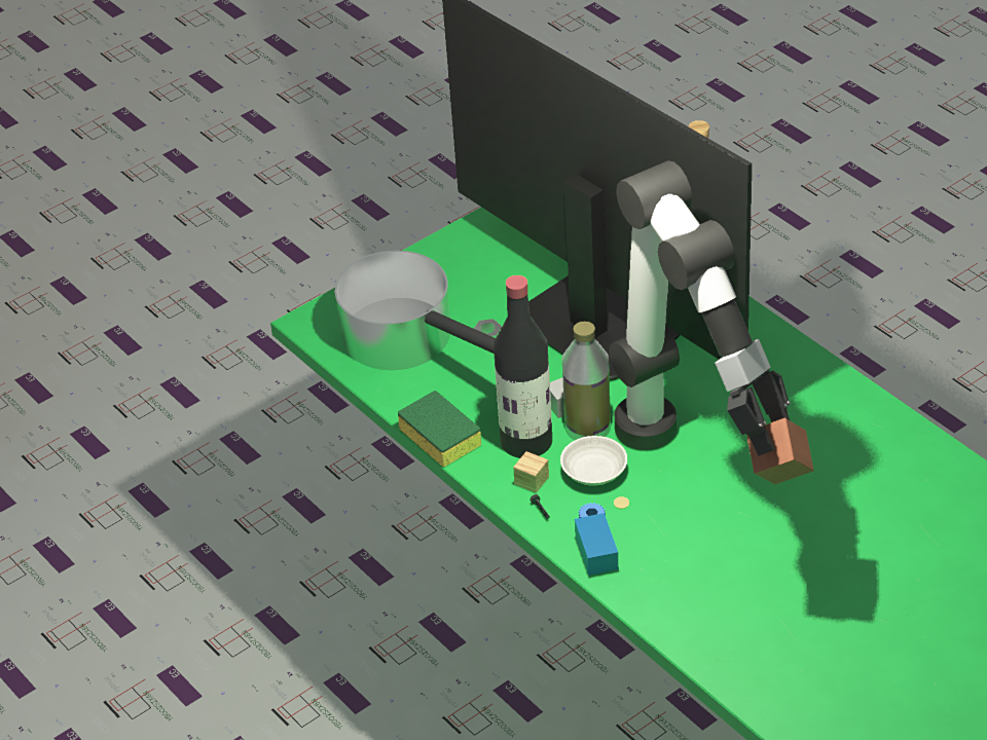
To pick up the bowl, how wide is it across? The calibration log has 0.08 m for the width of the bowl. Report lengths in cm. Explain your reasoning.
Actual size ≈ 8.0 cm (as stated)
Answer: 8.0 cm
